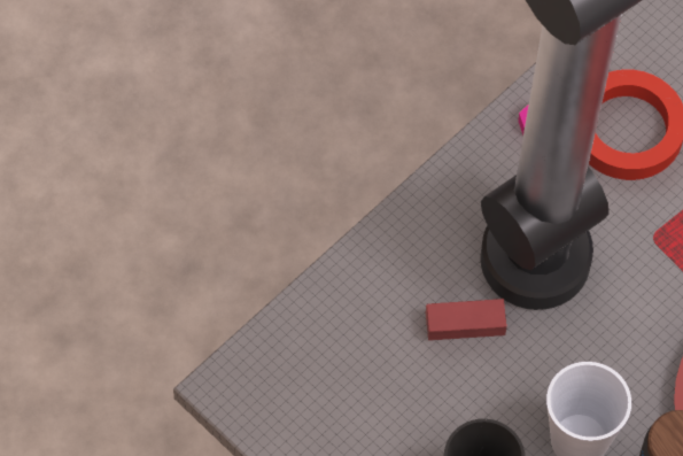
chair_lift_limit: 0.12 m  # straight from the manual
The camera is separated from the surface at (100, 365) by 3.57 m.
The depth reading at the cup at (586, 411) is 2.62 m.
